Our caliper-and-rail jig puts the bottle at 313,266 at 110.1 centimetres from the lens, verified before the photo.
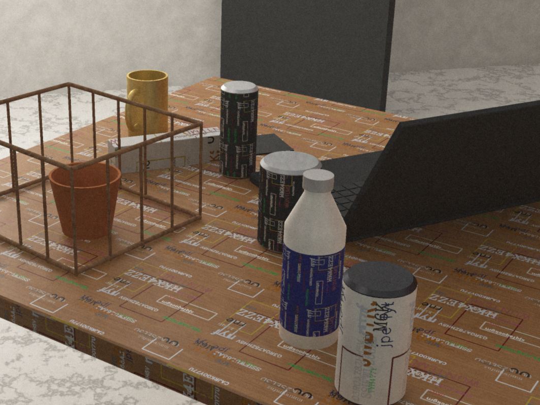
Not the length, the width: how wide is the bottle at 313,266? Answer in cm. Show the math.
Distance from the camera = 110.1 cm (your figure)
Endpoints: (282, 257), (343, 260)
Span in pixels = √((343 − 282)² + (260 − 257)²) = 61 px
Focal length ≈ 960 px
True span = distance from the camera × span in pixels ÷ focal length = 110.1 × 61 ÷ 960 = 7.0 cm
